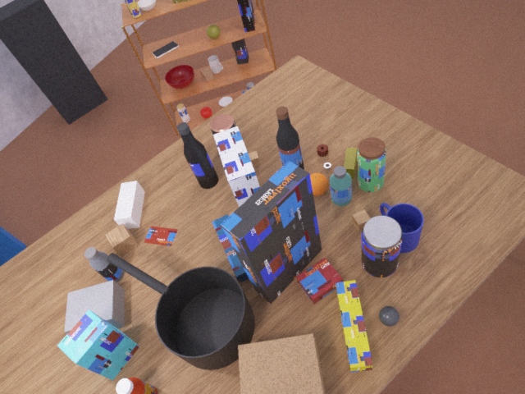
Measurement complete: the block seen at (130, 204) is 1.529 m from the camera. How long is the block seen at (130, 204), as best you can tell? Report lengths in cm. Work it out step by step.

Depth ≈ 152.9 cm (given)
Endpoints: (126, 226), (133, 182)
Span in pixels = √((133 - 126)² + (226 - 182)²) = 45 px
Focal length ≈ 410 px
Real span = depth × span in pixels / focal length = 152.9 × 45 / 410 = 16.8 cm
